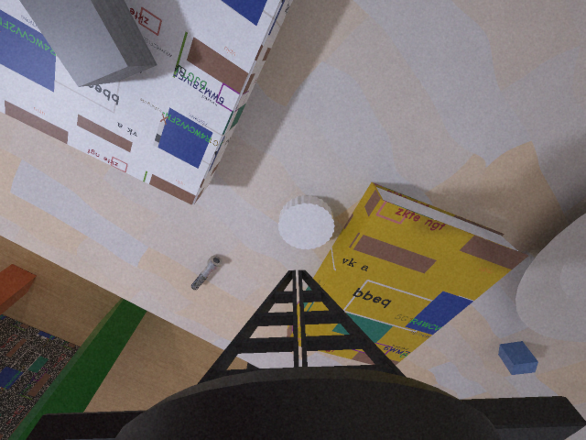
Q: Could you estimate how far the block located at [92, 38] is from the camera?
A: 97 mm
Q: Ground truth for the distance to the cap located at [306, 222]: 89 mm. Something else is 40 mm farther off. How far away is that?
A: 129 mm
